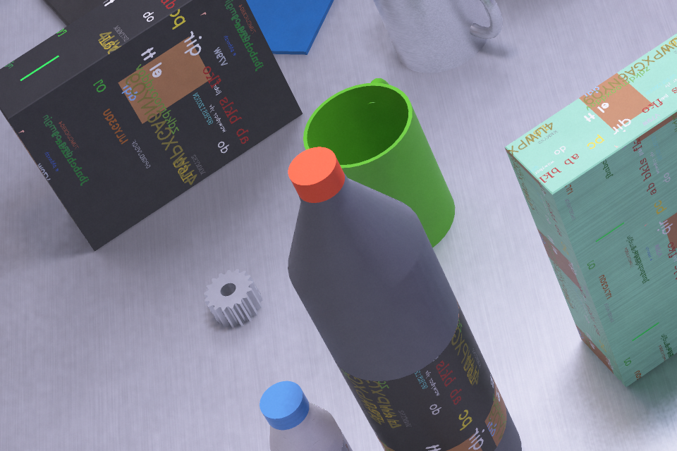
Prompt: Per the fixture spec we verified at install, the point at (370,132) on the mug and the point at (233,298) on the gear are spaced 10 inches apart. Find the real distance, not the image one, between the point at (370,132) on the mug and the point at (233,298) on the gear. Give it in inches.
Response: 10 inches

